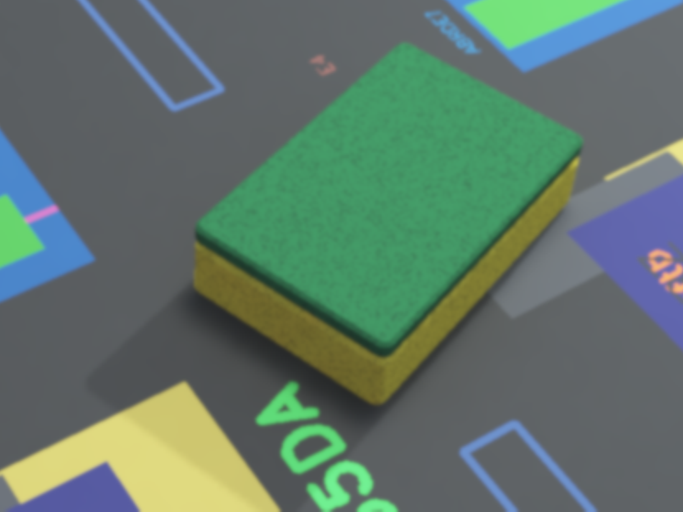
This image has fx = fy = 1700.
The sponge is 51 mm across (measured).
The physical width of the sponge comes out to 51 mm.
